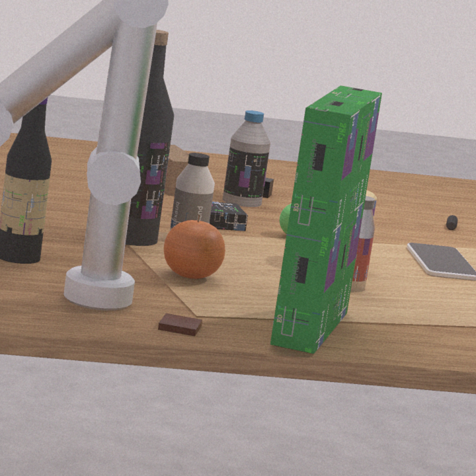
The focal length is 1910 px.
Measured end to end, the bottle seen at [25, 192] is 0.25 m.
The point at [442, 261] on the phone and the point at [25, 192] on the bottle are 0.8 m apart.
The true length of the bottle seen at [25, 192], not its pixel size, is 0.25 m.
